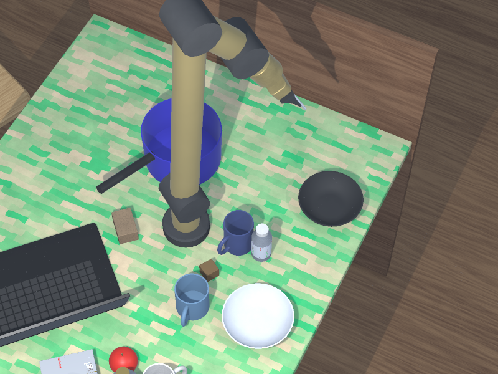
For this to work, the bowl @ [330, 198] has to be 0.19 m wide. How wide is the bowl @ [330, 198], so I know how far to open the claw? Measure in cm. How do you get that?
Distance from the camera ~ 292.4 cm
Endpoints: (298, 198), (363, 198)
Size in pixels = 363 - 298 = 65 px
Focal length ~ 1190 px
Real size = distance from the camera * size in pixels / focal length = 292.4 * 65 / 1190 = 16.0 cm
